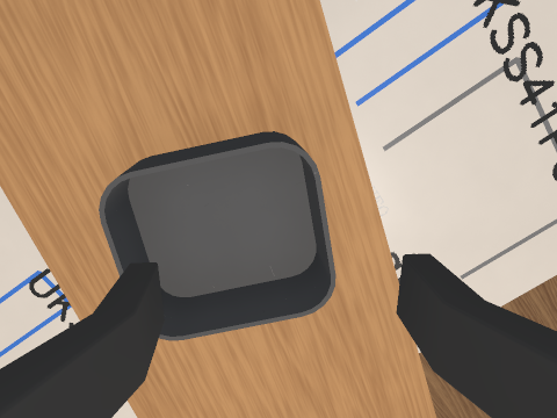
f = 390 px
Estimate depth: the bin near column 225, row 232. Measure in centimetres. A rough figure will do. About 29 cm.
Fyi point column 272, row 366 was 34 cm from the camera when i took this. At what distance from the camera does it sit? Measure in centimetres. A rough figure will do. 34 cm.
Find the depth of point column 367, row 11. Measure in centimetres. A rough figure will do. About 26 cm.
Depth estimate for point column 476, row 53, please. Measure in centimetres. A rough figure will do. About 28 cm.
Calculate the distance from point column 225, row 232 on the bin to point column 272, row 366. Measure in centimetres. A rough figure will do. About 13 cm.
